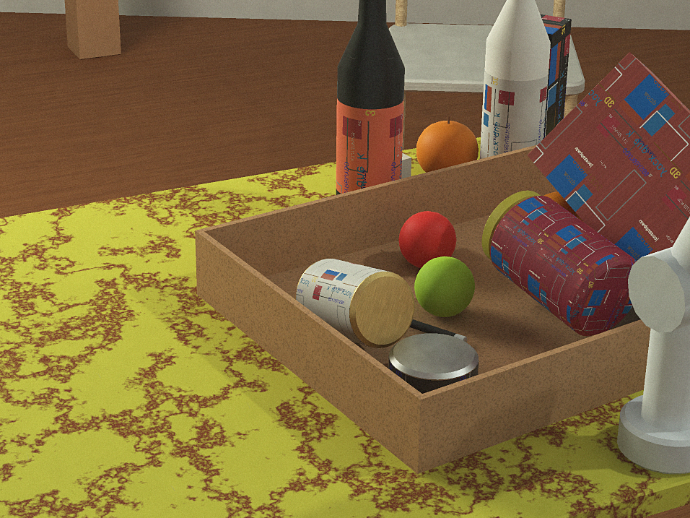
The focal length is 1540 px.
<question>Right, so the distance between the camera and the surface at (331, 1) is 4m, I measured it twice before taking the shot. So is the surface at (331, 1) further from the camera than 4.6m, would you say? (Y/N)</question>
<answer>N.</answer>
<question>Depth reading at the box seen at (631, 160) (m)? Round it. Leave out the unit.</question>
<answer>1.2</answer>
